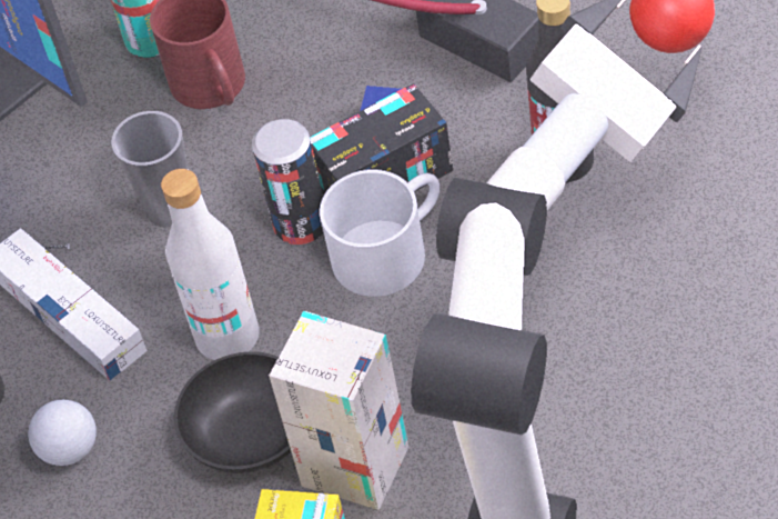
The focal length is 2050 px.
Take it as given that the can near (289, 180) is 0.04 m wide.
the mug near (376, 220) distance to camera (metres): 1.56
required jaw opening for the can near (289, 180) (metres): 0.04
